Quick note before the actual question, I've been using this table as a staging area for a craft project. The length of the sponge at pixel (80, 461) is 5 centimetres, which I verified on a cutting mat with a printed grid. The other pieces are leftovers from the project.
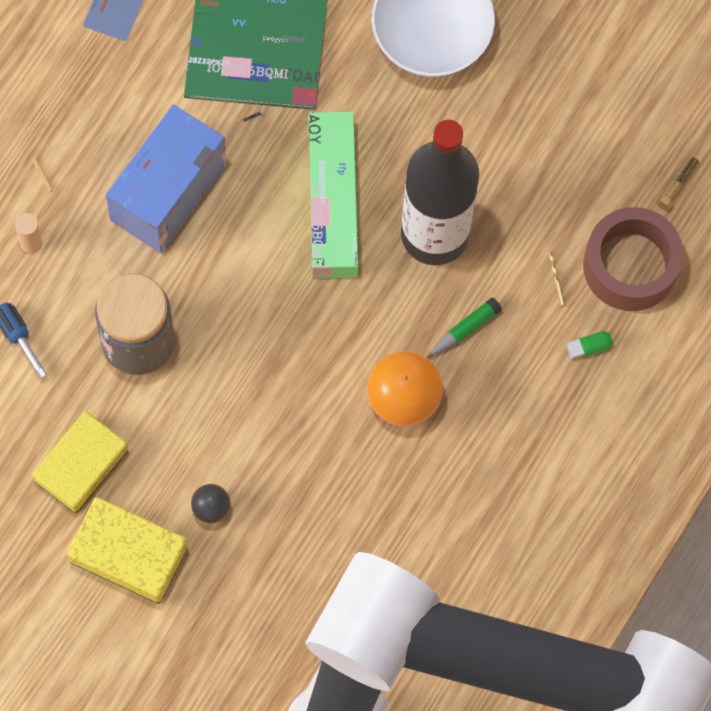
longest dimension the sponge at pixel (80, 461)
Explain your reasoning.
True size ≈ 5.0 cm, as given
Answer: 5.0 cm
